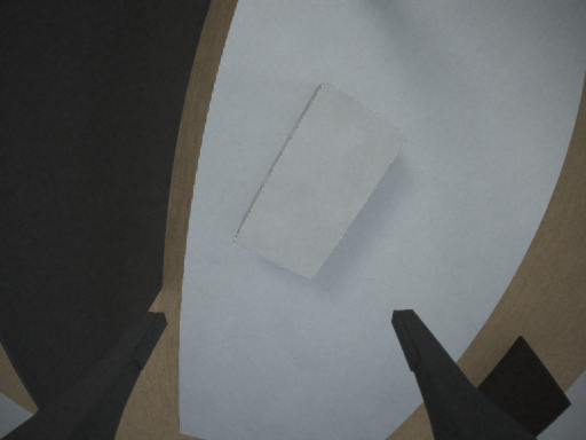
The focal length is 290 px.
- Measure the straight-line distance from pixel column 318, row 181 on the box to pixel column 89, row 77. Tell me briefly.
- Somewhere around 552 mm.
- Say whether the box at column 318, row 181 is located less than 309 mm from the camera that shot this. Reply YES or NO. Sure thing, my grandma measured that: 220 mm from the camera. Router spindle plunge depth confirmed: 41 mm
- YES.
